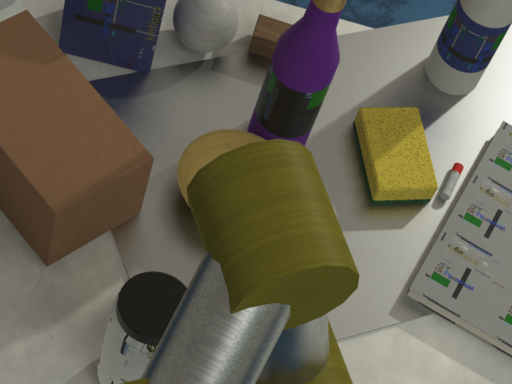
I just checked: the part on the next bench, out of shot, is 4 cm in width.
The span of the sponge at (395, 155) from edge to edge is 7 cm.
